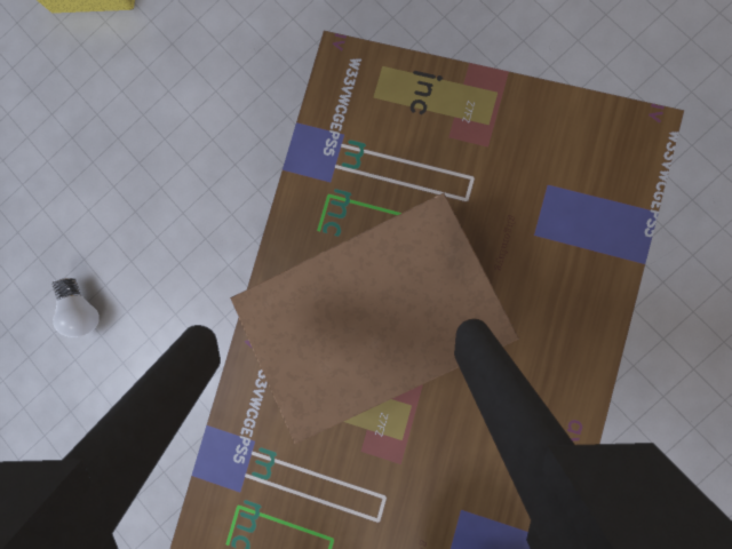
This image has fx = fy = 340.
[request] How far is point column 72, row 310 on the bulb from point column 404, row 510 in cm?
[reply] 26.2cm.
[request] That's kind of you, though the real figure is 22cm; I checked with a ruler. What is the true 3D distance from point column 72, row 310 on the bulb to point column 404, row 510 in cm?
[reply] 22cm.
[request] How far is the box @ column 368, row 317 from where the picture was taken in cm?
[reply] 15.6cm.
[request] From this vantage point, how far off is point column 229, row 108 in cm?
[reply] 21.2cm.
